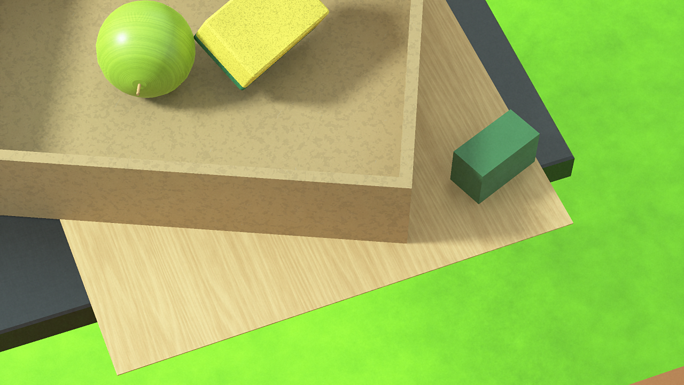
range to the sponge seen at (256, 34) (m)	1.37
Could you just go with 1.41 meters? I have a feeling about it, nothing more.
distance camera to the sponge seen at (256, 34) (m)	1.37
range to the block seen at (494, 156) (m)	1.34
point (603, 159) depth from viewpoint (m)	2.55
